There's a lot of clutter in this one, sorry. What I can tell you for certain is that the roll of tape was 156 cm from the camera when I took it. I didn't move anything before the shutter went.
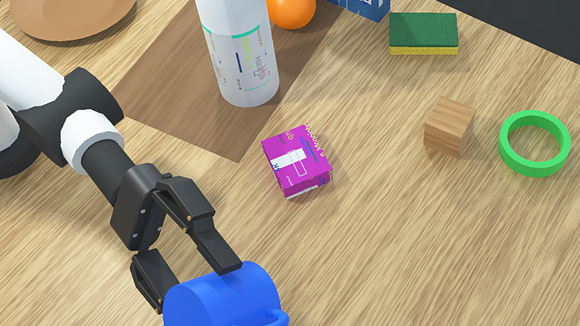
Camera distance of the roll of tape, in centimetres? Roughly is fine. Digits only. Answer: 156
